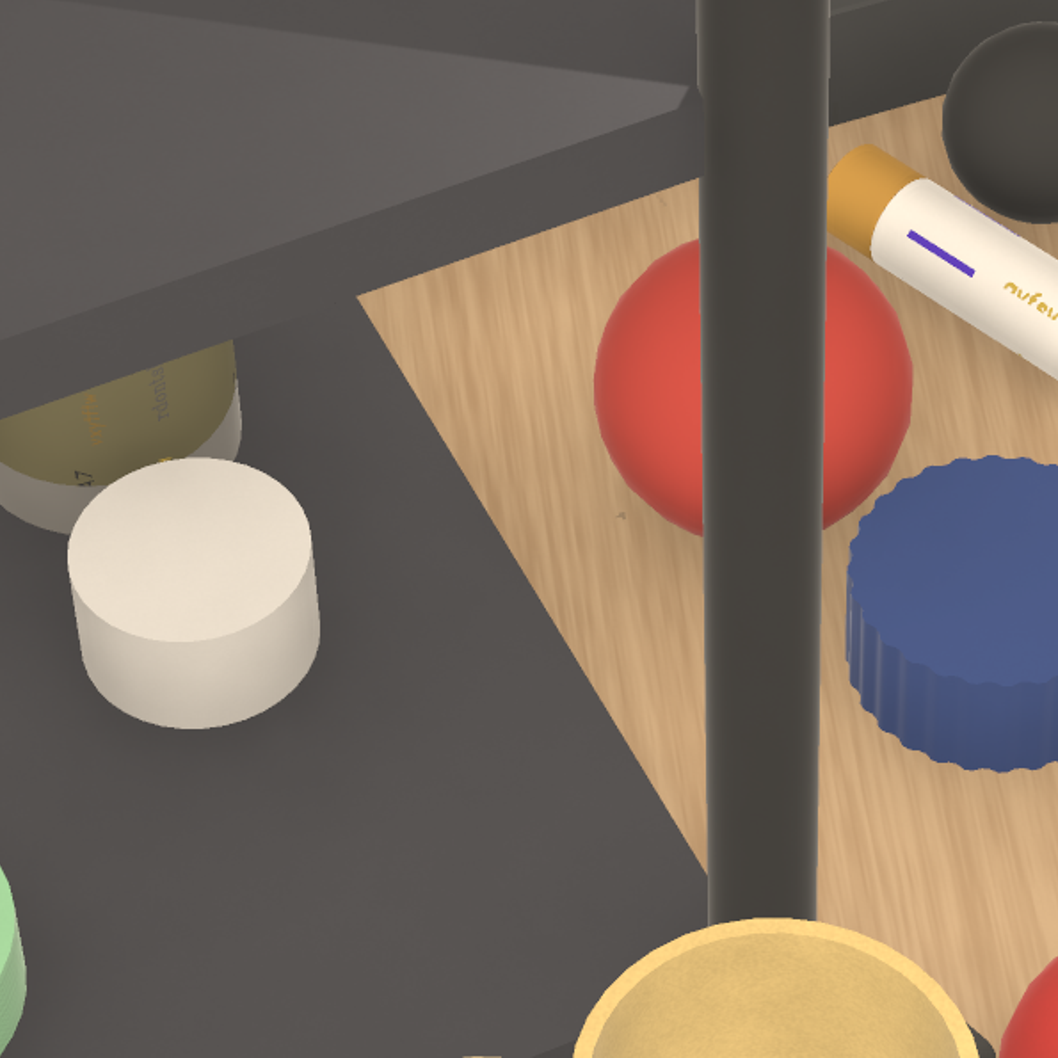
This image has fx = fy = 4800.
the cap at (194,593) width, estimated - 4.5 cm.
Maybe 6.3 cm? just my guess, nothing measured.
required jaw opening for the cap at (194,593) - 4.5 cm.
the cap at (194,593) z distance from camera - 90.8 cm.
